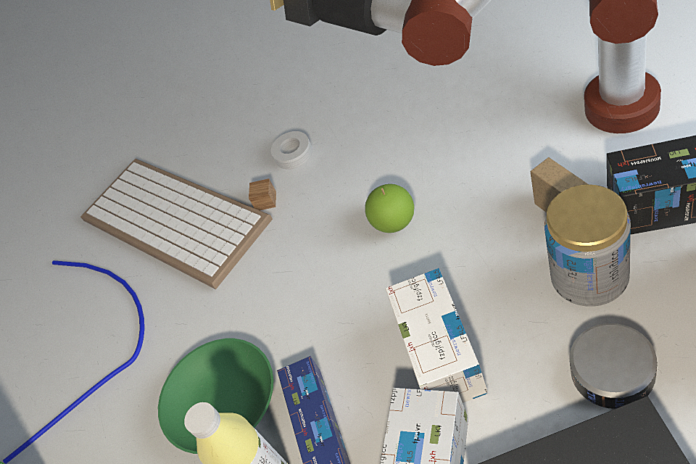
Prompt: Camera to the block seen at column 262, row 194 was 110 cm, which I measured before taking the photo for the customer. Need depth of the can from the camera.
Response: Around 79.2 cm

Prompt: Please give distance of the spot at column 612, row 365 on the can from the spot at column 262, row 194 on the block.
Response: Around 54.7 cm

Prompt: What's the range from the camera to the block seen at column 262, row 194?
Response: 110 cm

